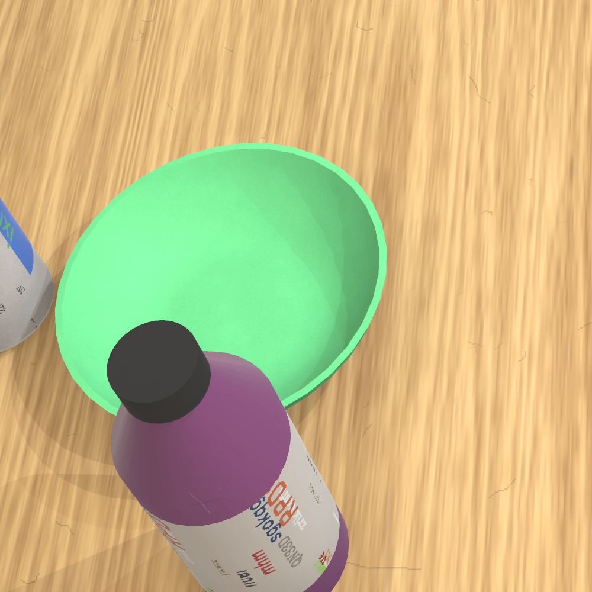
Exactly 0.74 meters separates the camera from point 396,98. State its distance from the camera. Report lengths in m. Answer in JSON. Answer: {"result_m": 0.74}
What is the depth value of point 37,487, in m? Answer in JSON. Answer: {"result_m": 0.675}
